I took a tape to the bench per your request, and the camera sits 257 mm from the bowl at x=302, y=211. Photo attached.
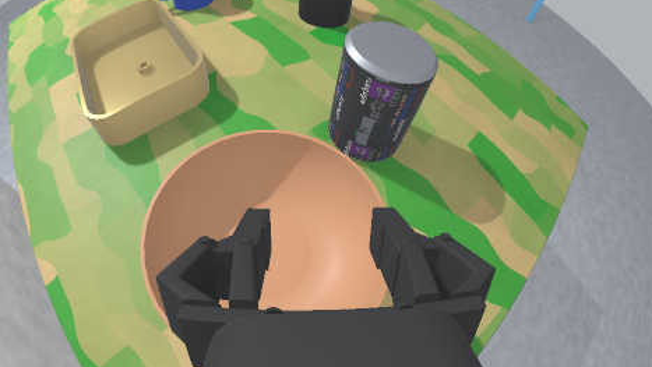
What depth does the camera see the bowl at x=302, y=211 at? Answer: 257 mm
